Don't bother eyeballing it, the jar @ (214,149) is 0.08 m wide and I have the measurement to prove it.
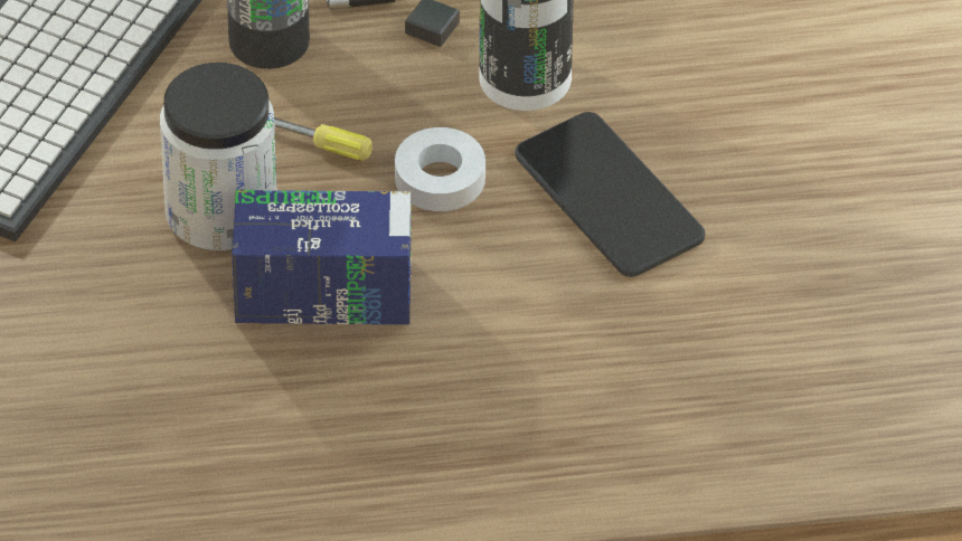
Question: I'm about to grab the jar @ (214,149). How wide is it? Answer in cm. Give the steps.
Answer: True size ≈ 8.0 cm, as given
There's nothing to calculate: the width is 8.0 cm.
